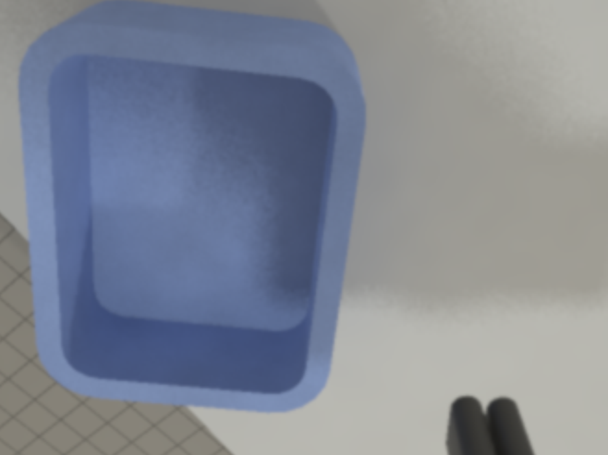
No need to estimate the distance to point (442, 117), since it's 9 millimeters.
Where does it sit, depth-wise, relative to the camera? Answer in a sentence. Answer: That 9 millimeters doesn't fit this picture. I'd estimate 209 millimeters.
